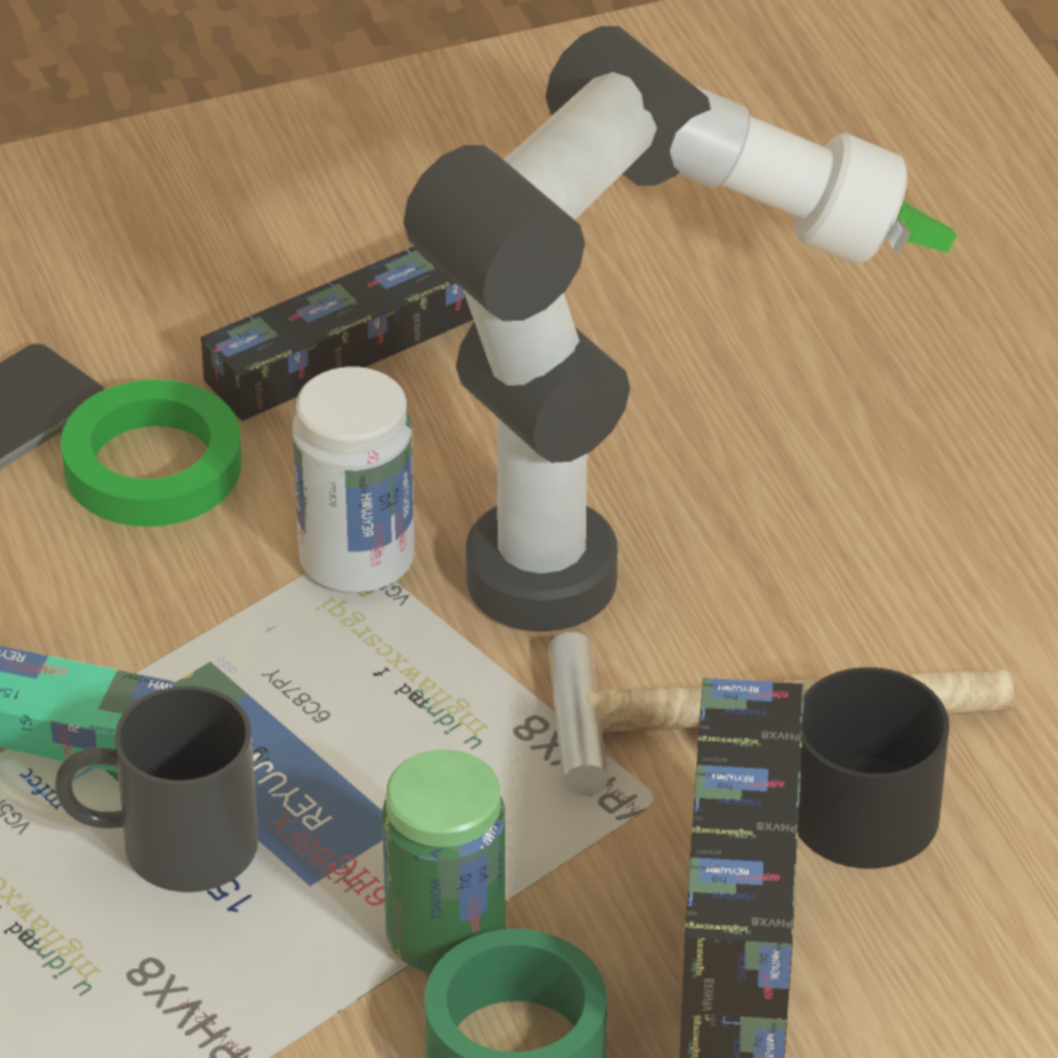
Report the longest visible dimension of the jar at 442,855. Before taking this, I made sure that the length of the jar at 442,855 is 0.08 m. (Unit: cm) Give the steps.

Physical size = 8.0 cm (your figure)
There's nothing to calculate: the length is 8.0 cm.
